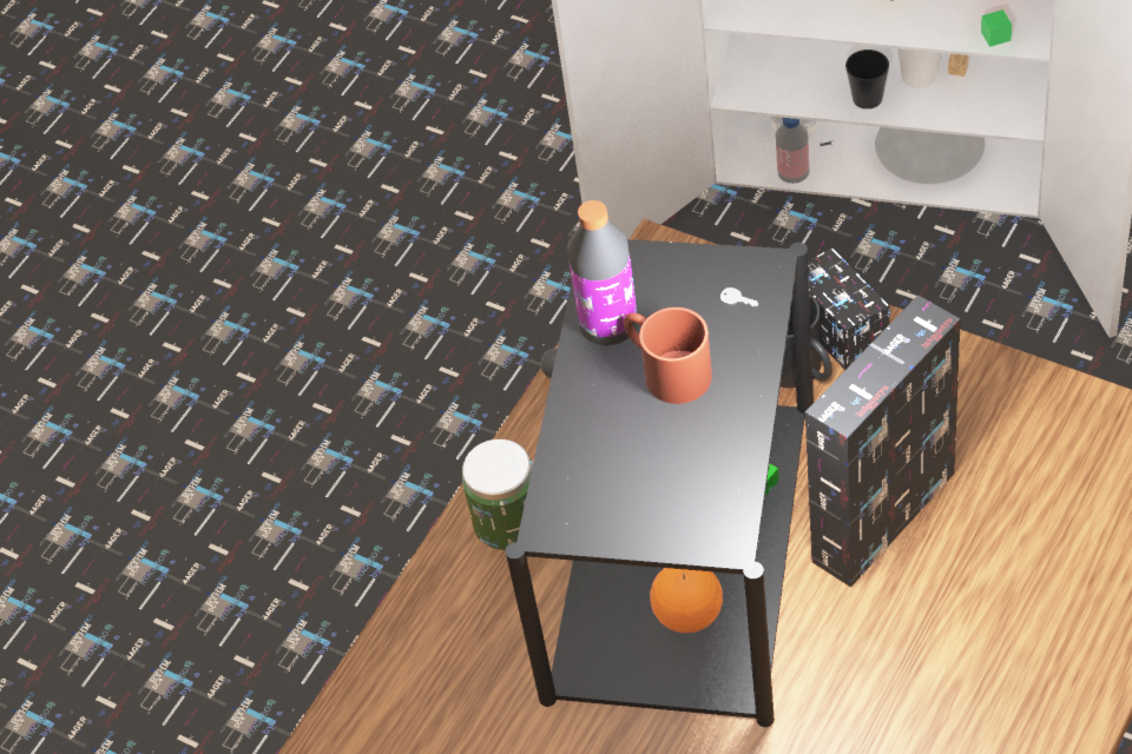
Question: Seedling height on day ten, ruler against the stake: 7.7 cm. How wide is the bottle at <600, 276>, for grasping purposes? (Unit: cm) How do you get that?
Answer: Depth ≈ 256.7 cm
Endpoints: (572, 277), (629, 268)
Span in pixels = √((629 - 572)² + (277 - 268)²) = 58 px
Focal length ≈ 2420 px
Real span = depth × span in pixels / focal length = 256.7 × 58 / 2420 = 6.2 cm
